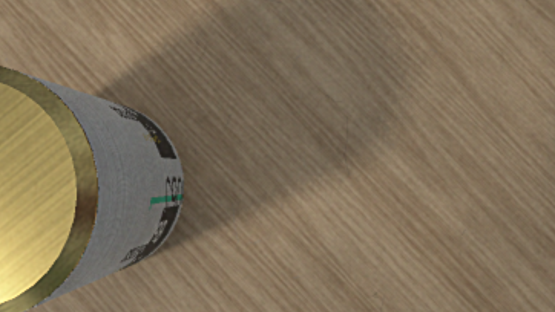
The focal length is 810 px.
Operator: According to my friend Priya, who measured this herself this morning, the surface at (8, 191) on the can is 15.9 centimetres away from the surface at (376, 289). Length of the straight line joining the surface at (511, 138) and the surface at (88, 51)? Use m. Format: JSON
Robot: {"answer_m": 0.167}
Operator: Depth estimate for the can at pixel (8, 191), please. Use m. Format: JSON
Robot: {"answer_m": 0.197}
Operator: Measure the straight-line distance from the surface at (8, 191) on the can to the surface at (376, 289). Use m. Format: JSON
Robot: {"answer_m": 0.159}
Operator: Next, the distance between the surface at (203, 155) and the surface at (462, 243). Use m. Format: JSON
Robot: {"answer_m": 0.104}
